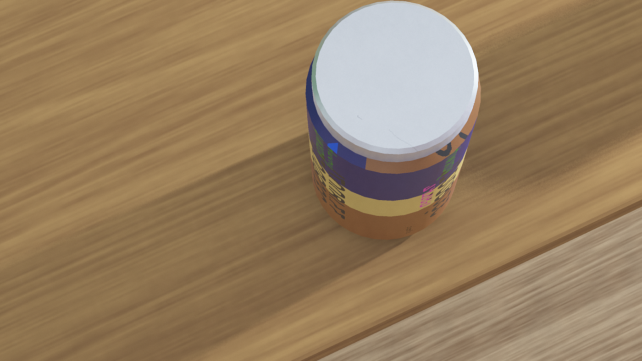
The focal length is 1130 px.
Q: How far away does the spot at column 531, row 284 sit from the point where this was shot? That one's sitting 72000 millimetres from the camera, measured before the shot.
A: That 72000 millimetres doesn't fit this picture. I'd estimate 1540 millimetres.
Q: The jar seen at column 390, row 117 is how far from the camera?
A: 513 millimetres
